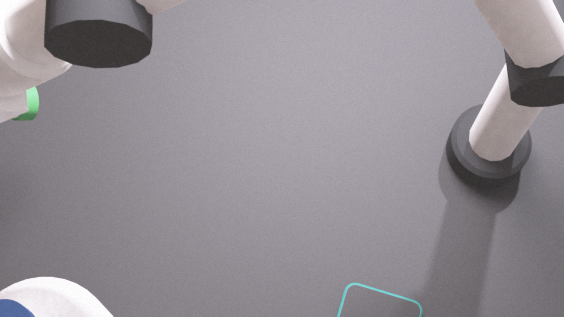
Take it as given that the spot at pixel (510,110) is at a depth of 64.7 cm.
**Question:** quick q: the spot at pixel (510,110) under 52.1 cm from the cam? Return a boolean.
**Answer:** false

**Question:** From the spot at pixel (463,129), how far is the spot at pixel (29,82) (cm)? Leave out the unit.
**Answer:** 38

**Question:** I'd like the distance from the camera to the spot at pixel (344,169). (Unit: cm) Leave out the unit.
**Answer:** 76.8

